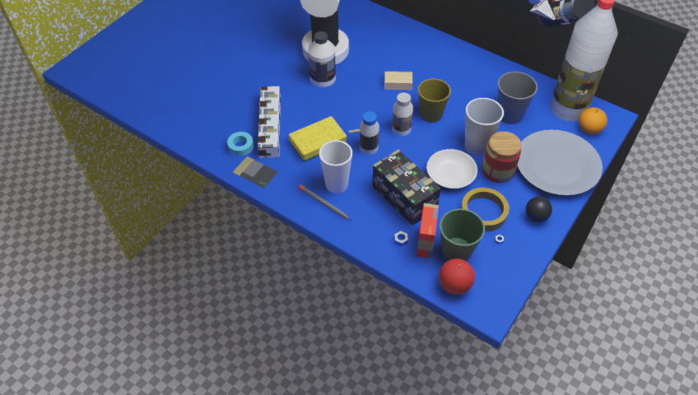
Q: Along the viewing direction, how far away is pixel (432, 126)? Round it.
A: approximately 159 cm
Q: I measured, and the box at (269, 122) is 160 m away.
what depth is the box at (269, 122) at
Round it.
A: I think there's been a mix-up: it looks like 156 cm, not 160 m.
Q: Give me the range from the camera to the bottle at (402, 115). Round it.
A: approximately 152 cm
